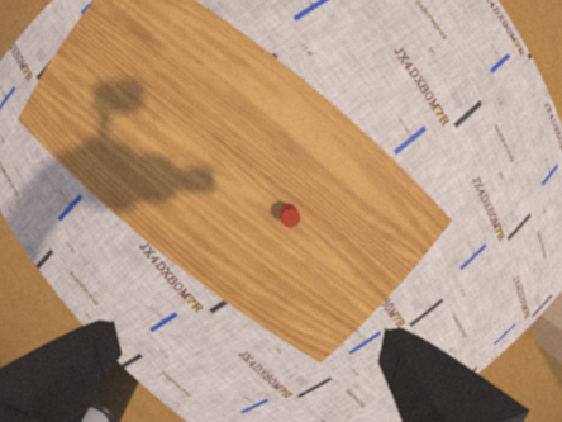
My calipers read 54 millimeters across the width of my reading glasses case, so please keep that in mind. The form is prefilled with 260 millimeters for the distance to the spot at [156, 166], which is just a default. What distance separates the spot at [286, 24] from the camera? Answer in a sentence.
Along the camera's viewing axis, the spot at [286, 24] is 333 millimeters out.

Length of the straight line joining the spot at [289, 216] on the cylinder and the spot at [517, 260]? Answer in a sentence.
In the real scene, the spot at [289, 216] on the cylinder and the spot at [517, 260] are separated by 396 millimeters, point to point.

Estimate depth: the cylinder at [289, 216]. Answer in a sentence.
Along the camera's viewing axis, the cylinder at [289, 216] is 351 millimeters out.

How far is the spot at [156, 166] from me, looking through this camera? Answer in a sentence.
The spot at [156, 166] is at a depth of 360 millimeters.

